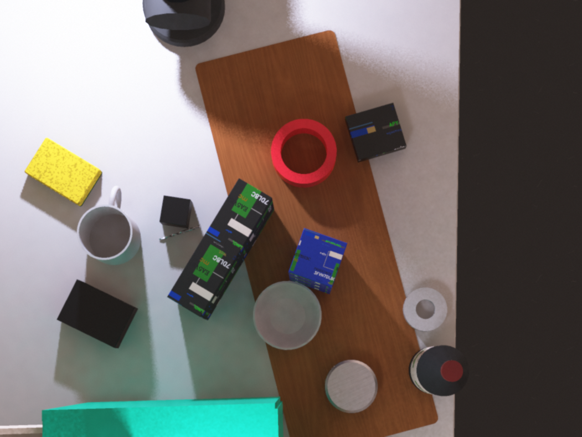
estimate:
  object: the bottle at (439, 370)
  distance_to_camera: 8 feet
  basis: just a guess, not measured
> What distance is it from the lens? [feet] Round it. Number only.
6
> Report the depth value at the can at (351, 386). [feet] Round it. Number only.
7
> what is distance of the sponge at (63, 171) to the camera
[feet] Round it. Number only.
7
